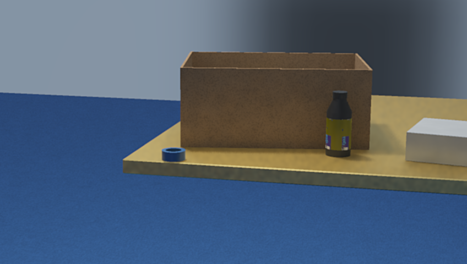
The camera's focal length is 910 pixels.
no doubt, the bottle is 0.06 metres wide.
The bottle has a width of 0.06 metres.
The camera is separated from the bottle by 2.21 metres.
